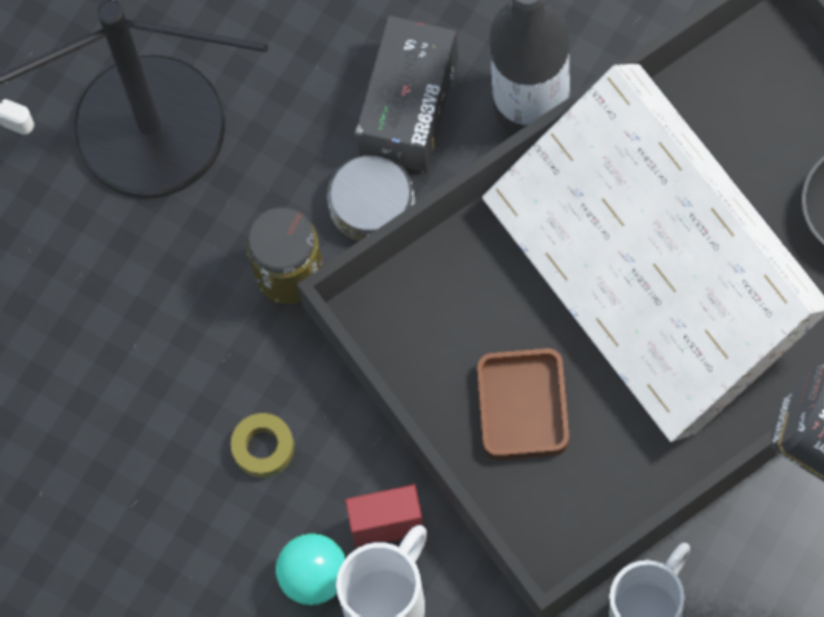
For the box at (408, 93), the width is 8 cm.
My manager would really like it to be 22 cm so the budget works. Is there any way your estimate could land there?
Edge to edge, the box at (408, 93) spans 8 cm.
